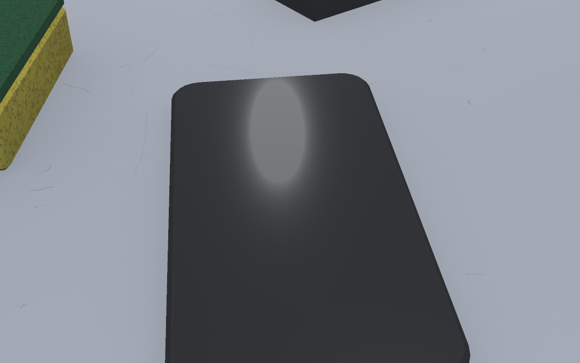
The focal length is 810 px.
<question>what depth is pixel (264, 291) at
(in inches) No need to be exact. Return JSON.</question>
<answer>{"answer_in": 8}</answer>
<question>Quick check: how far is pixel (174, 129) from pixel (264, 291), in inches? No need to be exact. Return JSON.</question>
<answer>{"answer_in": 3}</answer>
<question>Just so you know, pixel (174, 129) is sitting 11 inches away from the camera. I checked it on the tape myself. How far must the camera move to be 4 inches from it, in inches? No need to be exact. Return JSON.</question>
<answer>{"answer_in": 7}</answer>
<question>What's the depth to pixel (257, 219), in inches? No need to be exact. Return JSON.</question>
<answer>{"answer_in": 9}</answer>
